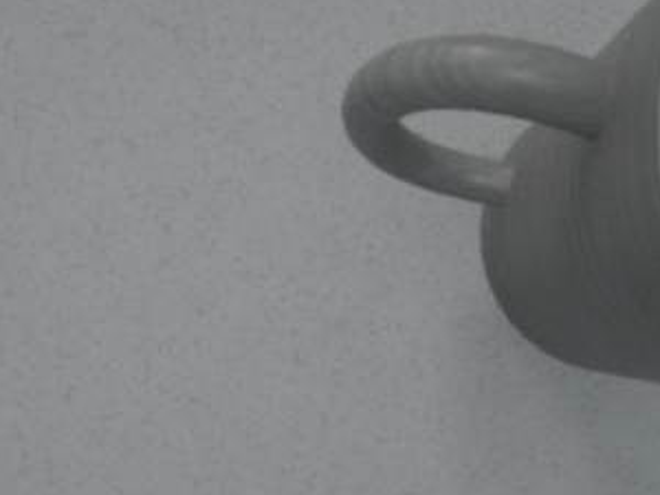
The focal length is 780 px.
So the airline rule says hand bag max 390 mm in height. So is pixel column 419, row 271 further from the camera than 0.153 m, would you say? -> Yep
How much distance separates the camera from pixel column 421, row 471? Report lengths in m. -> Approx. 0.193 m
